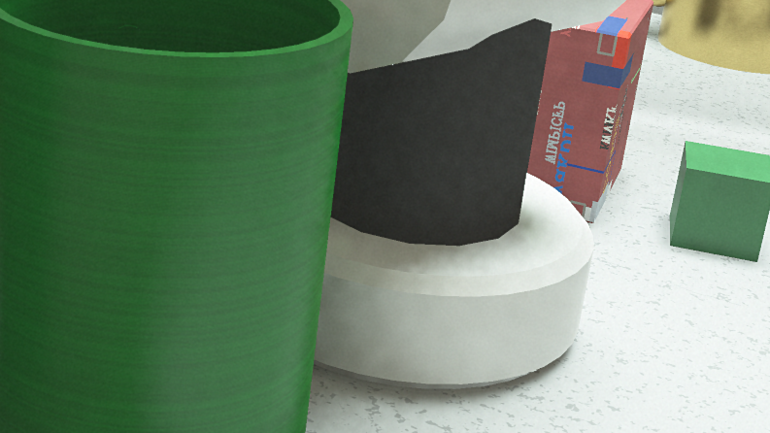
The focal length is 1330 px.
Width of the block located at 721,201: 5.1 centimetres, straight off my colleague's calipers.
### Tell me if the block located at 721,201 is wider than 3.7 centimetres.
Yes.

